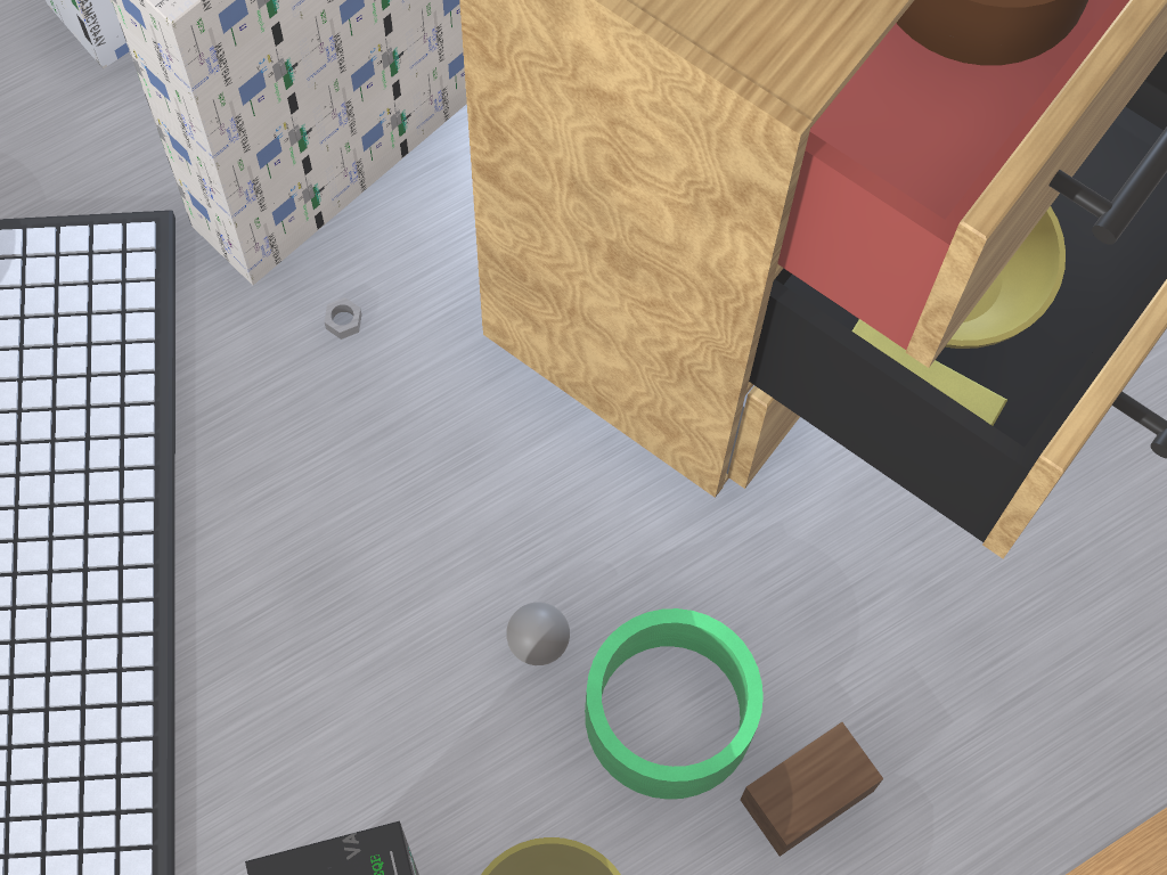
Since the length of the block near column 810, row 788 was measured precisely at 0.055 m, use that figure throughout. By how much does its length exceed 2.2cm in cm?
3.3
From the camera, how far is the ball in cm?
91.1
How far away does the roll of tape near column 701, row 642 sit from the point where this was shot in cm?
92
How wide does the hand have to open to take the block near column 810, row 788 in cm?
3.2
